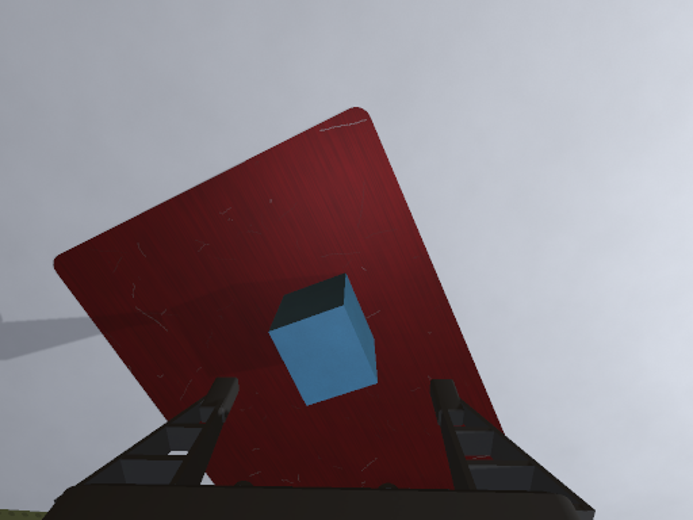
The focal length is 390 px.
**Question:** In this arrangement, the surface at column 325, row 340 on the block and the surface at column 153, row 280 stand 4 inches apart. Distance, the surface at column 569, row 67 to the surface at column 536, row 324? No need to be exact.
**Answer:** 5 inches

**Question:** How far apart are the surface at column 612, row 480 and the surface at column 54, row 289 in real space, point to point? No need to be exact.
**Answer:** 14 inches

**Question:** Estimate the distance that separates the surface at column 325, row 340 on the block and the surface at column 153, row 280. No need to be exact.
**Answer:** 4 inches

